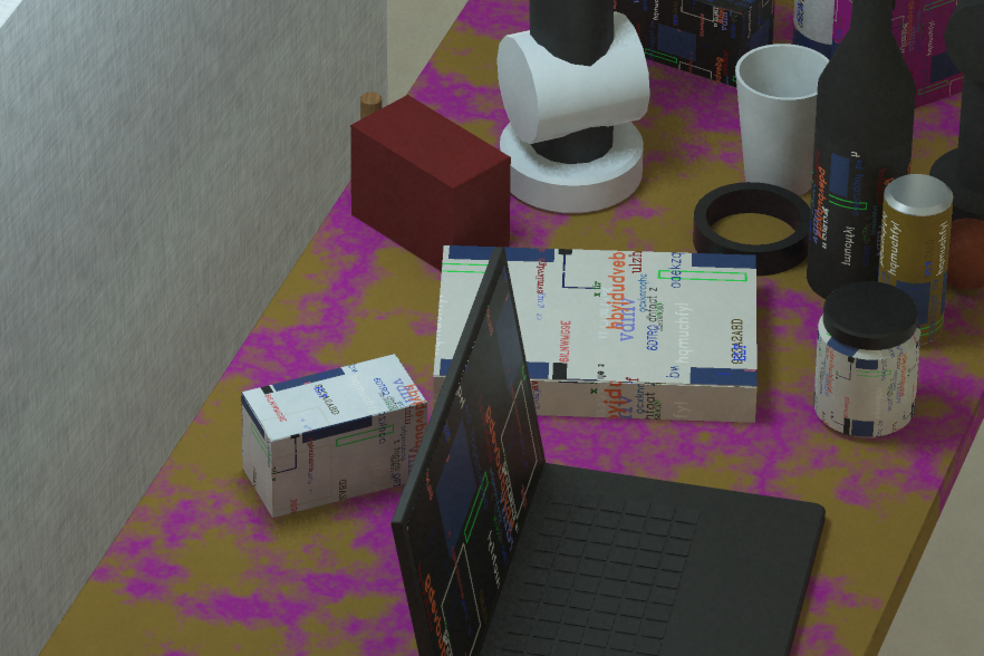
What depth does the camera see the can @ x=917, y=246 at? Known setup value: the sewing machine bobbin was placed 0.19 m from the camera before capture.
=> It's roughly 3.8 m from the lens.
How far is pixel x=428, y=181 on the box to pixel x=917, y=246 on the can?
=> Somewhere around 0.39 m.
